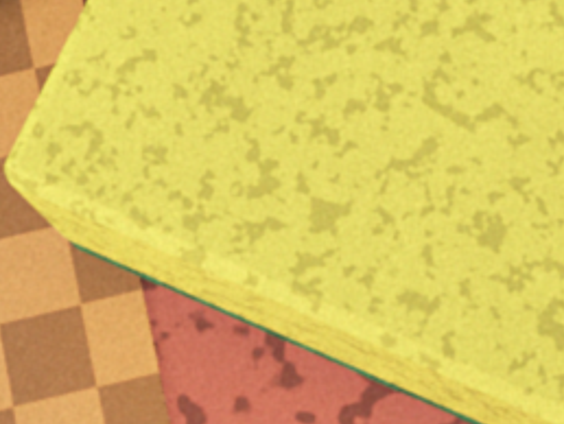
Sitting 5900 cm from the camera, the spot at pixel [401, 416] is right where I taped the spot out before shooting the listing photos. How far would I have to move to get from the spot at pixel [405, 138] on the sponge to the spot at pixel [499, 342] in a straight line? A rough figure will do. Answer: 3 cm
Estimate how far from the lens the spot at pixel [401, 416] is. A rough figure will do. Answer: That 5900 cm doesn't fit this picture. I'd estimate 25 cm.
